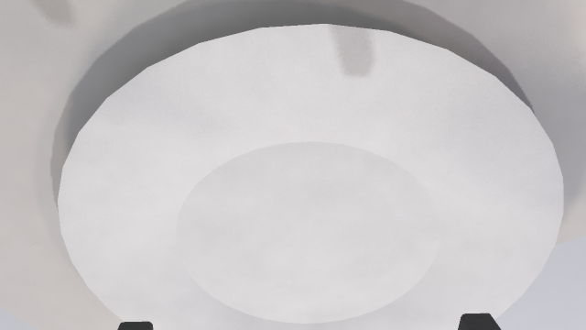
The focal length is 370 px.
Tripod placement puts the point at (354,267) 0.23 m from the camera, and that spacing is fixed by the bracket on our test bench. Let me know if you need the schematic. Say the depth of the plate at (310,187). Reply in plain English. 0.192 m.
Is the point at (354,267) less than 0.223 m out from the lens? Nope
